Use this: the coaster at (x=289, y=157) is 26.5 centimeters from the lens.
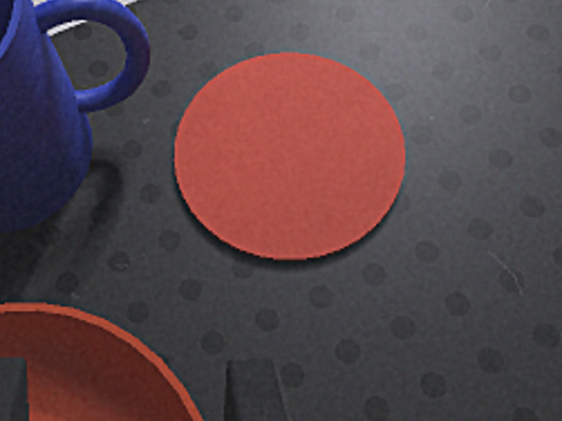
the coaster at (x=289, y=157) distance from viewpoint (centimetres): 26.5
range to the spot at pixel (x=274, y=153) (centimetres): 26.6
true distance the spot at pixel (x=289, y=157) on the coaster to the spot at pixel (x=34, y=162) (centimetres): 8.5
